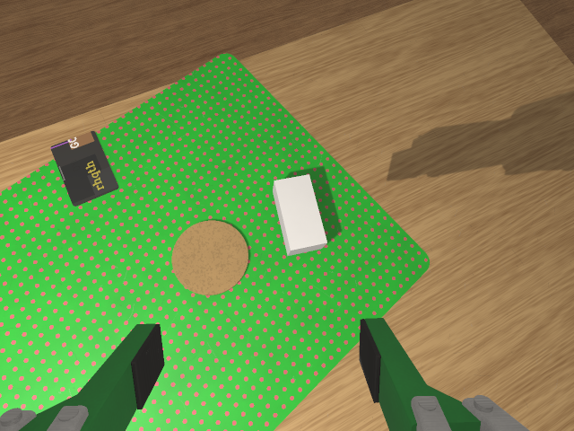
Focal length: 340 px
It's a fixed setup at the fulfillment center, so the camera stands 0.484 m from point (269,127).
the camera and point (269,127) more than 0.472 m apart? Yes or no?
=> yes
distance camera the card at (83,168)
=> 0.44 m
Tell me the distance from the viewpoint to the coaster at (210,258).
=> 0.419 m
